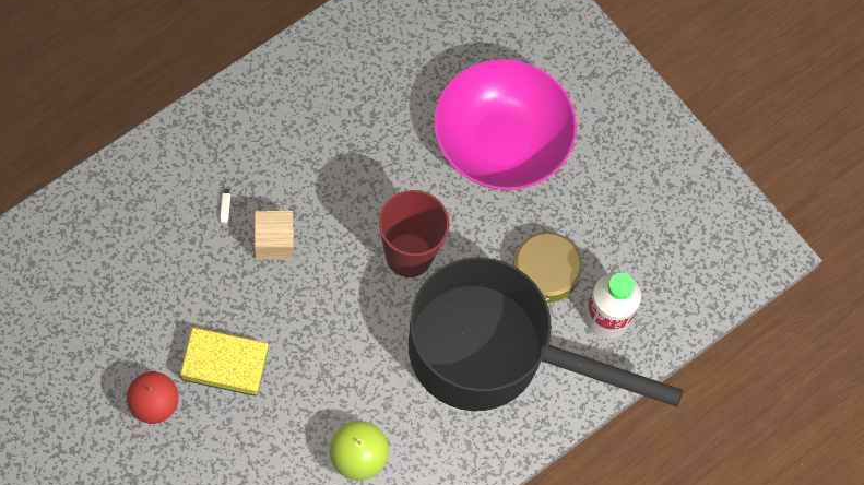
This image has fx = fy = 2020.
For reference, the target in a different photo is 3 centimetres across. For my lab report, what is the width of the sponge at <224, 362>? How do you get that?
Distance ≈ 247.7 cm
Edge pixels: (218, 388), (229, 336)
Size in pixels = √((229 − 218)² + (388 − 336)²) = 53 px
Real size = distance × size in pixels / focal length = 247.7 × 53 / 2020 = 6.5 cm
